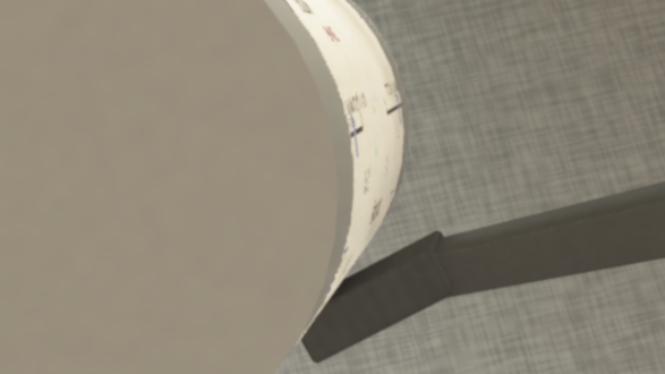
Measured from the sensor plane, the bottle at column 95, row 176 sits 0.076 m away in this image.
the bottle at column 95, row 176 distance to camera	0.076 m
